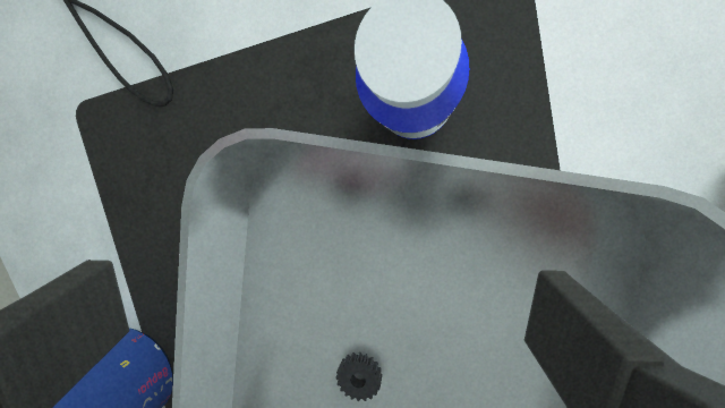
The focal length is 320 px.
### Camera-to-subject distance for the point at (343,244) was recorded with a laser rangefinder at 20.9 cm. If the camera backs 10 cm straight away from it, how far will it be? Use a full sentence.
Going by the figure you gave, it's 30.9 cm.

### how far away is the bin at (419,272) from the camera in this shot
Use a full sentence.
The distance from the camera to the bin at (419,272) is 20.3 cm.

